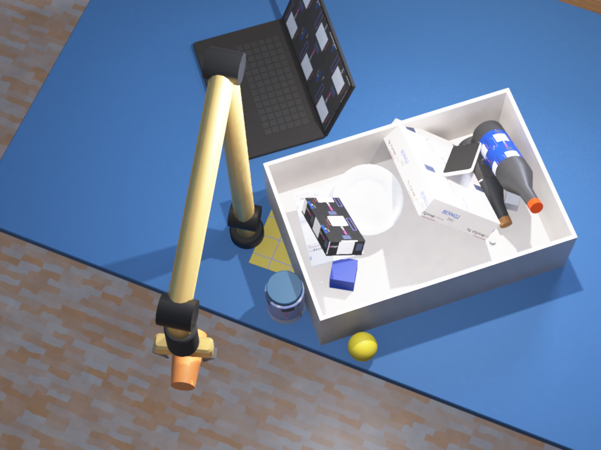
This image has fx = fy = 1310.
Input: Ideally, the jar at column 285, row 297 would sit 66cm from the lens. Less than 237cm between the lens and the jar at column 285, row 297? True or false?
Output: false
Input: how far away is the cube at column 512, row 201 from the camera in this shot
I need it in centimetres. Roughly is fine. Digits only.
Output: 307
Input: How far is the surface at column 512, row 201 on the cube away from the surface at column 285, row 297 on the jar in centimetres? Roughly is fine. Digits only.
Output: 60
